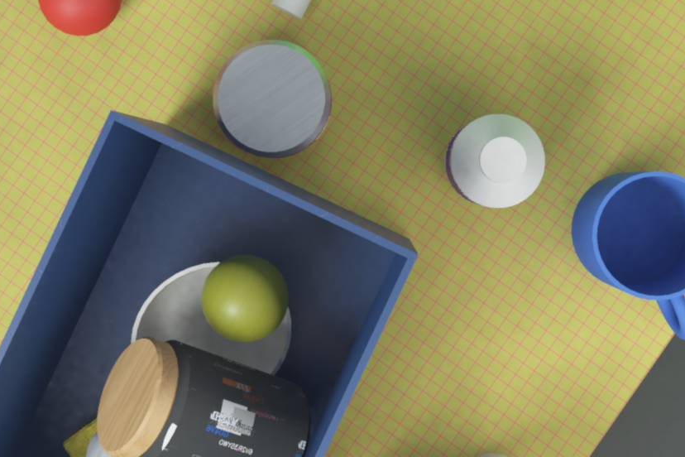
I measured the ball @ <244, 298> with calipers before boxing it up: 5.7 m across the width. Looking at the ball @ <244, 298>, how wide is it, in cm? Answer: 5.7 m can't be right. It looks like about 5.7 centimetres.
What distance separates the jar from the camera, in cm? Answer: Around 91.9 centimetres.
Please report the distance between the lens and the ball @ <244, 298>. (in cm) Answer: Around 95.4 centimetres.
